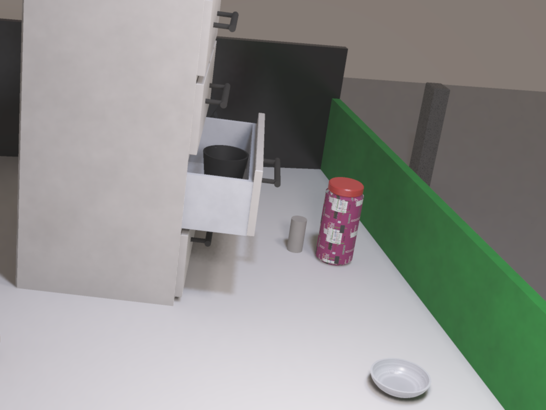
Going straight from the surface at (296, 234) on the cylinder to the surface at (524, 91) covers 533 cm.
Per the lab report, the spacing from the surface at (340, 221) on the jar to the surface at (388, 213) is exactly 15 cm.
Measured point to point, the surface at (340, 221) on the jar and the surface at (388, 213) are 15 cm apart.
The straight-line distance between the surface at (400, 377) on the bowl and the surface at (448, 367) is 10 cm.
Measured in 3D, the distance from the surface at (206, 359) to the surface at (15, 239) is 48 cm.
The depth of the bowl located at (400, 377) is 131 cm.
